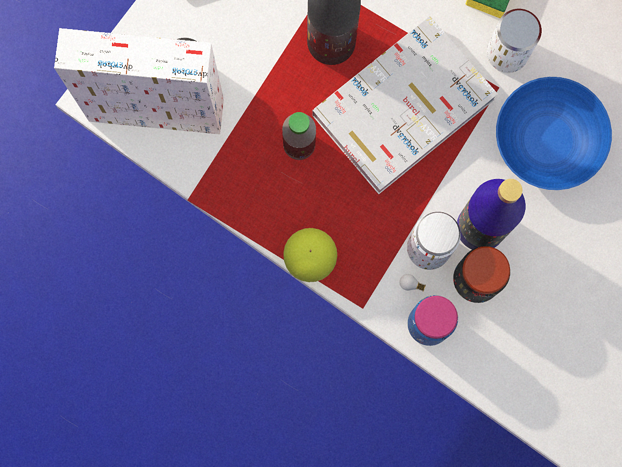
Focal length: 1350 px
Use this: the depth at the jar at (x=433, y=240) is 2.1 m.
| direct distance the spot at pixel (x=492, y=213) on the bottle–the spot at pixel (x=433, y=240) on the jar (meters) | 0.12 |
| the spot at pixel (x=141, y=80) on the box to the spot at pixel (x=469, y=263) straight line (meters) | 0.59 |
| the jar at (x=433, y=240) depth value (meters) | 2.1 |
